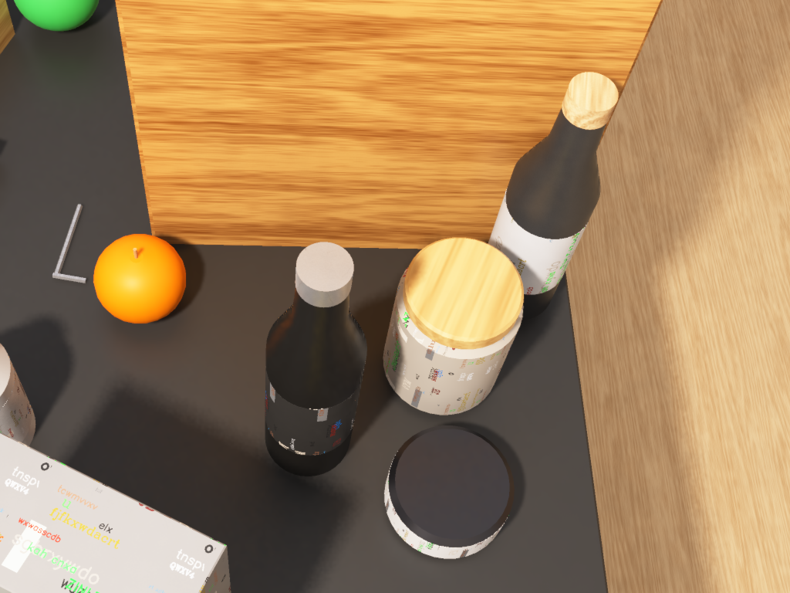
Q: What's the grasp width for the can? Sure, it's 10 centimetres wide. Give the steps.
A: True span = 10.0 cm (your figure)
No estimate is needed, so the answer is 10.0 cm.
